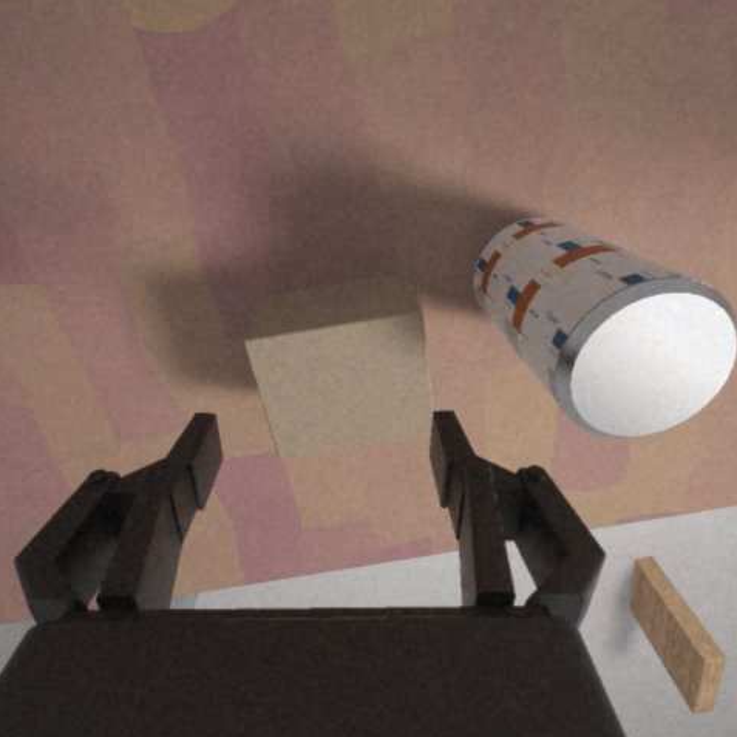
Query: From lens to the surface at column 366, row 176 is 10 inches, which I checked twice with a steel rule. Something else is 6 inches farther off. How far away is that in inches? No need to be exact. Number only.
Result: 16
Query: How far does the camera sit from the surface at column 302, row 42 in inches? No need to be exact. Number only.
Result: 9
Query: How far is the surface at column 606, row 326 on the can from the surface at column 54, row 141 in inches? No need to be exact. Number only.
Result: 11
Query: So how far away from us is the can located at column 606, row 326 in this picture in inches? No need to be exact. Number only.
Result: 6
